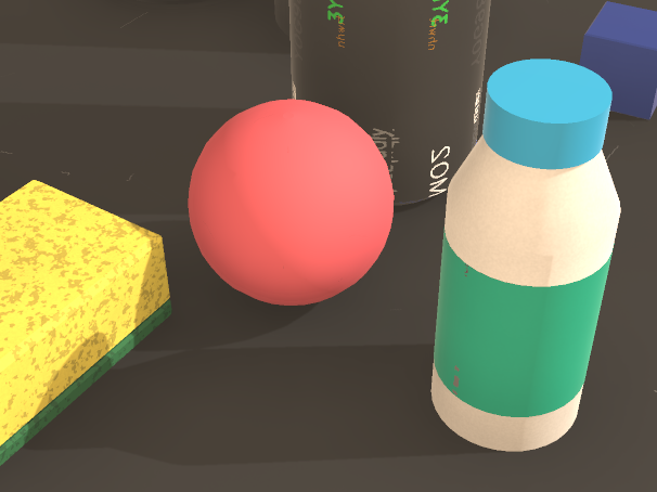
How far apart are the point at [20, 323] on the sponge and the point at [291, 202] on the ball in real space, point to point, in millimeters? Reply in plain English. 85 millimetres
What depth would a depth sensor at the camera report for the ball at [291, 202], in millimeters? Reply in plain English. 315 millimetres from the camera.
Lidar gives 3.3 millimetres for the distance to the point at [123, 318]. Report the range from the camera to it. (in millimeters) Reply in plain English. I think there's been a mix-up: it looks like 333 millimetres, not 3.3 millimetres.
